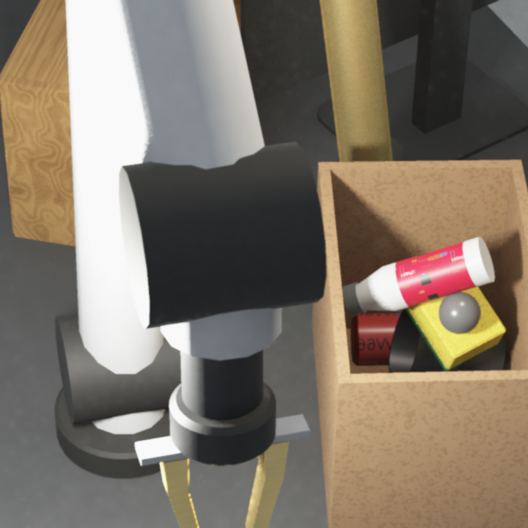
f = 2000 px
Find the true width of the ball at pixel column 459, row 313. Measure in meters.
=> 0.04 m
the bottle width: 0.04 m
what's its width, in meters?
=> 0.04 m
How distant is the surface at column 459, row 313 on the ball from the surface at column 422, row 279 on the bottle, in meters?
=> 0.04 m
